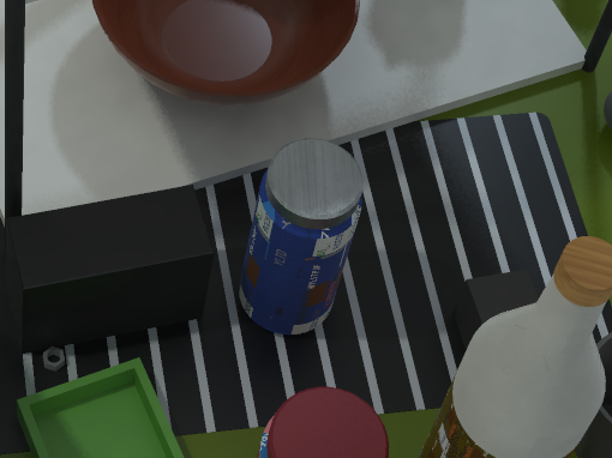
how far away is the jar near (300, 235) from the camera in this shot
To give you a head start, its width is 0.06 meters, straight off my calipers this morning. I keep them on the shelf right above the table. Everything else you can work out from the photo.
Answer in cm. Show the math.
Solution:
Real span ≈ 6.0 cm (given)
Edge pixels: (252, 224), (348, 248)
Span in the image = √((348 - 252)² + (248 - 224)²) = 99 px
Focal length ≈ 1740 px
Distance = focal length · real span / span in the image = 1740 · 6.0 / 99 = 105.5 cm
